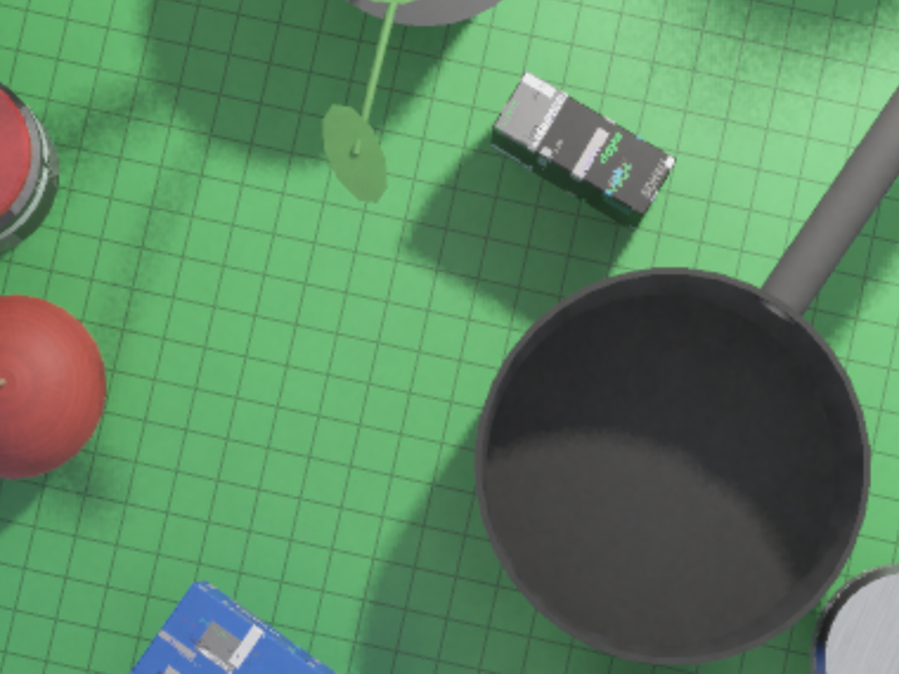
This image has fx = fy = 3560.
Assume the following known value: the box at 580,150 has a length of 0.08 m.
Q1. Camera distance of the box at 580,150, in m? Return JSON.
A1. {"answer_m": 1.63}

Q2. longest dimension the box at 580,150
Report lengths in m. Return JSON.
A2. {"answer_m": 0.08}

